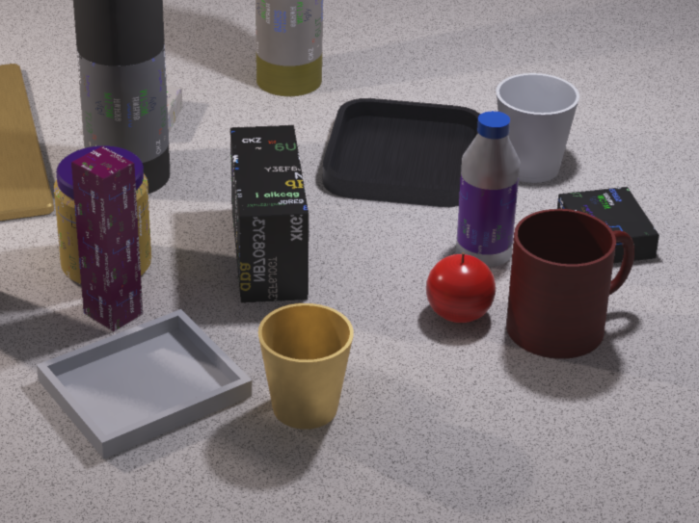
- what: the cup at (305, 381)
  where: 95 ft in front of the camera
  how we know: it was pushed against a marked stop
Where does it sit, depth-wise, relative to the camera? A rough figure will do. It looks closer to 5 ft, so I'd double-check that 95 ft.
